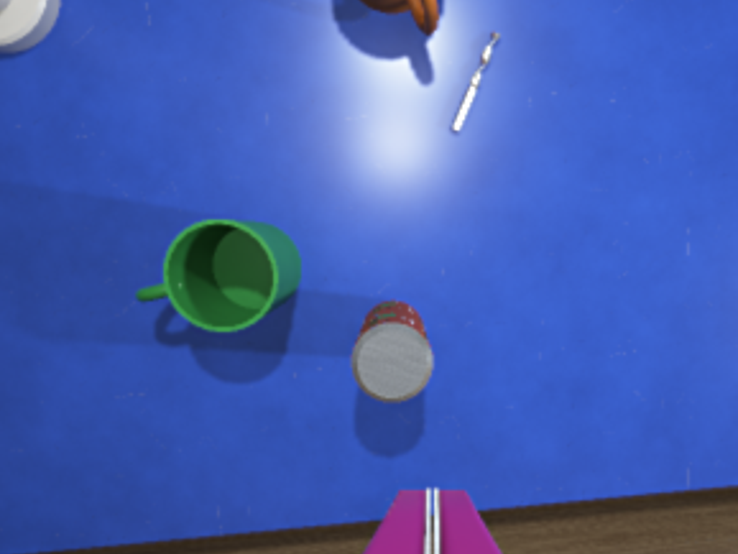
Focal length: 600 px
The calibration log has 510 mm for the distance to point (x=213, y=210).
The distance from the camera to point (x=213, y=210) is 510 mm.
